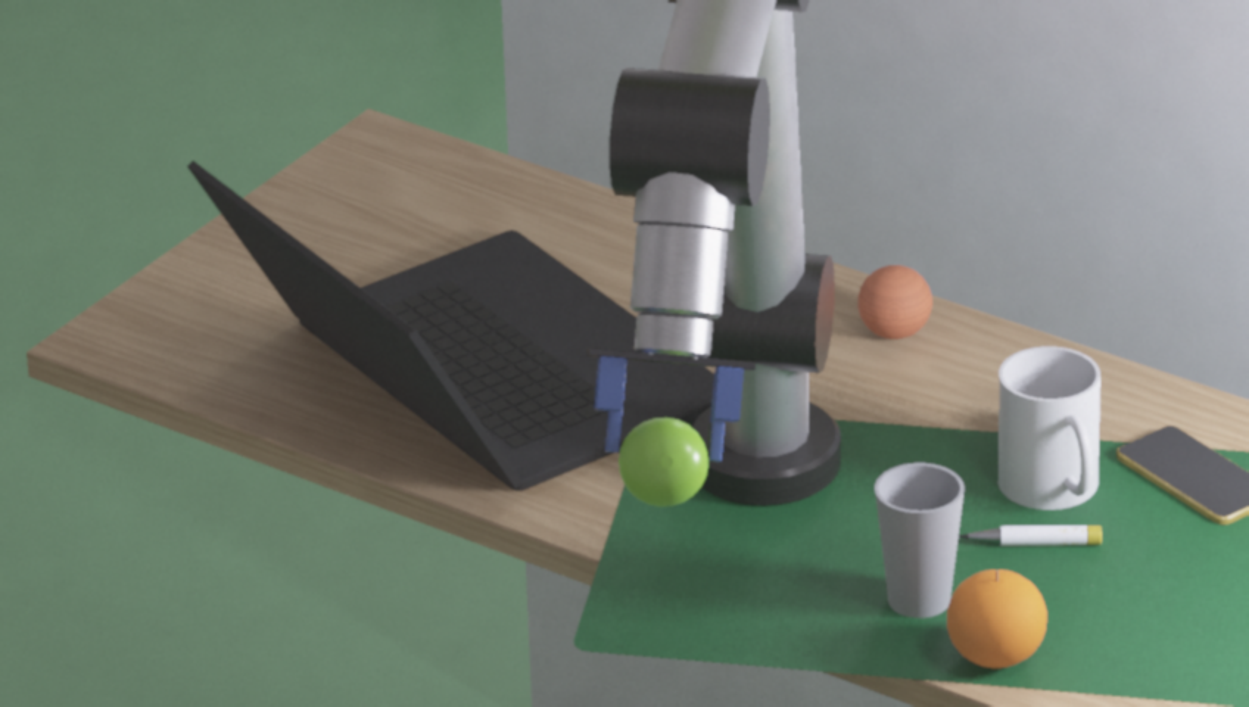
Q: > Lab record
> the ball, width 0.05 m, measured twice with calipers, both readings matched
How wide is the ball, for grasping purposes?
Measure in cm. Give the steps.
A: True size = 5.0 cm (your figure)
There's nothing to calculate: the width is 5.0 cm.
